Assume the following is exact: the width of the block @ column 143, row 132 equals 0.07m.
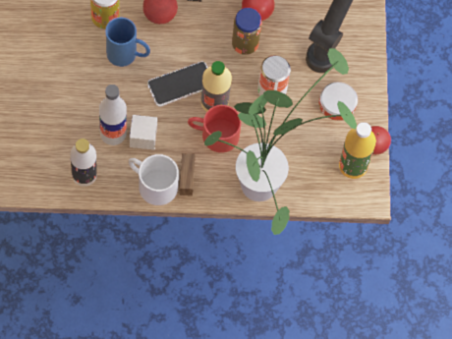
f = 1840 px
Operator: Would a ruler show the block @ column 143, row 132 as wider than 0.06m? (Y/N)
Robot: Y
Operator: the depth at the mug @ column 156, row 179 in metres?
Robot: 5.24m
